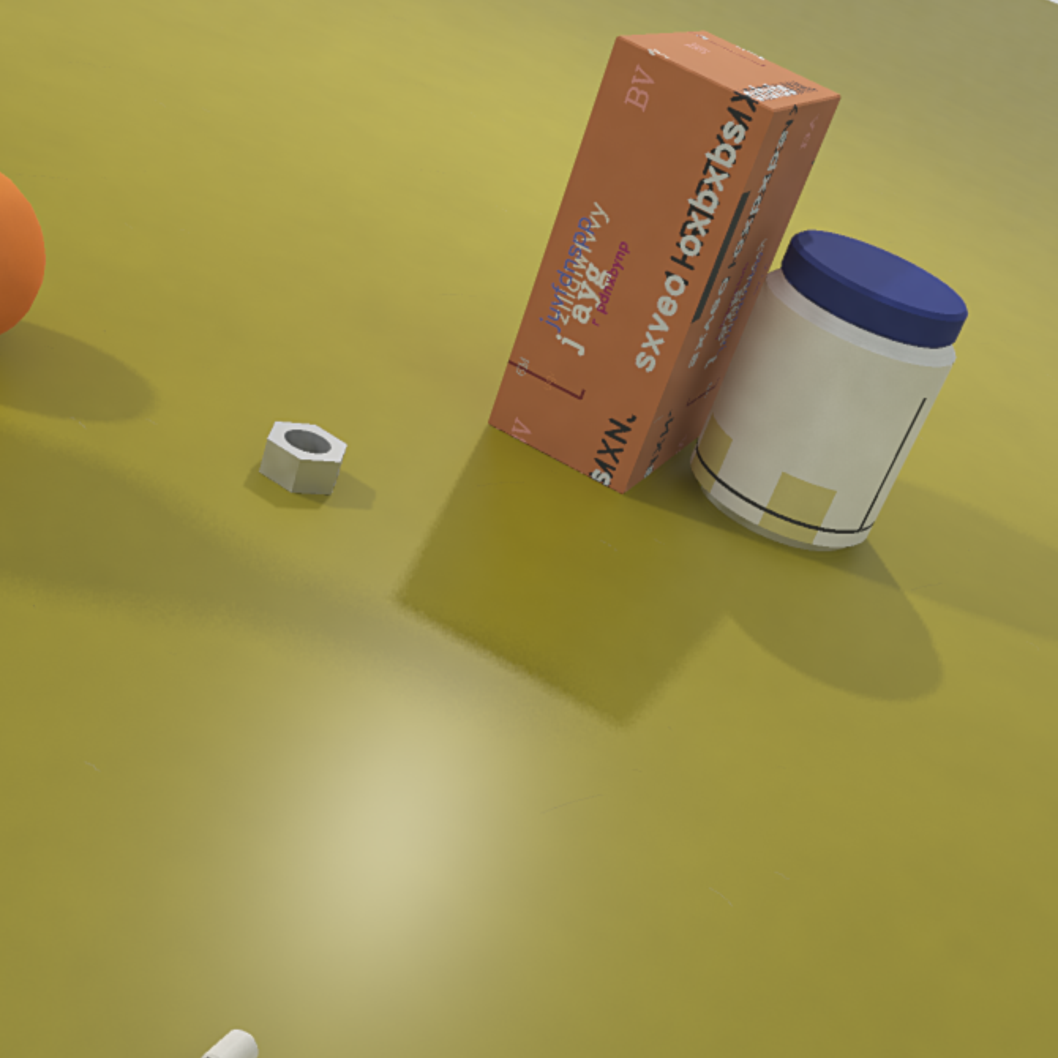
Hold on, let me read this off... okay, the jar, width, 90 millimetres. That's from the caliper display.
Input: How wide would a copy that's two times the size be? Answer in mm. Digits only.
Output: 180
